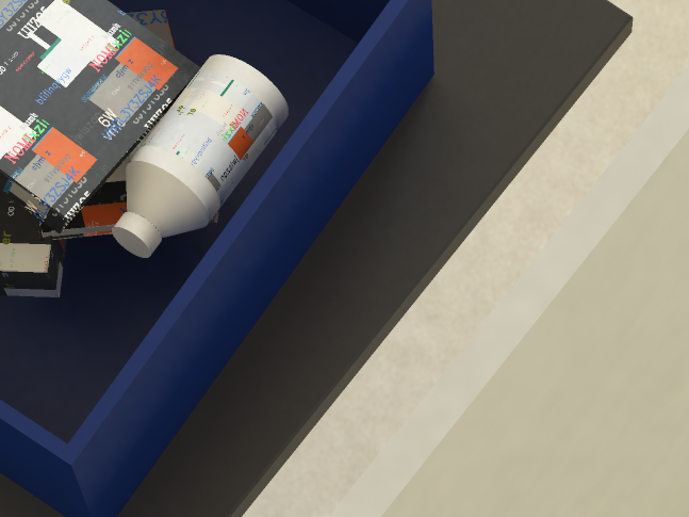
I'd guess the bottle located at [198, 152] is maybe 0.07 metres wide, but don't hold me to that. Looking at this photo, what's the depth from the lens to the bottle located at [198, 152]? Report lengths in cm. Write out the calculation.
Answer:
Real size ~ 6.4 cm
Opposite edges: (153, 131), (232, 190)
Size in pixels = sqrt((232 - 153)**2 + (190 - 131)**2) = 99 px
Focal length ~ 3360 px
Depth = focal length * real size / size in pixels = 3360 * 6.4 / 99 = 217.2 cm
